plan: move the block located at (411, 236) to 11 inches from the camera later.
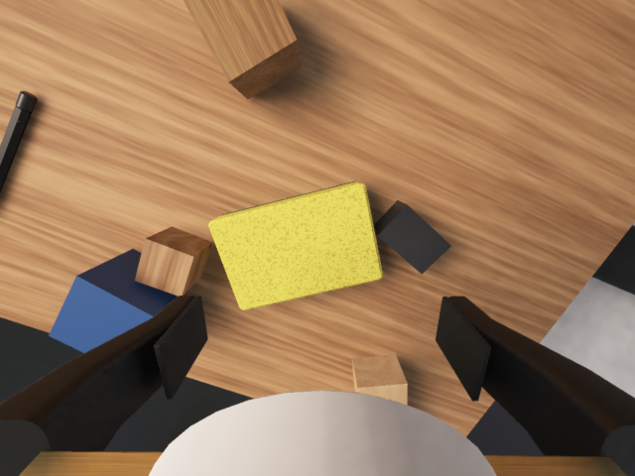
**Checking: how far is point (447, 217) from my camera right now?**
8.3 inches.

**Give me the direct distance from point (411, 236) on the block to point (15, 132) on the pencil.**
11.4 inches.

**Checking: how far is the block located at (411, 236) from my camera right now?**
7.5 inches.

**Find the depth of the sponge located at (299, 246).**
7.5 inches.

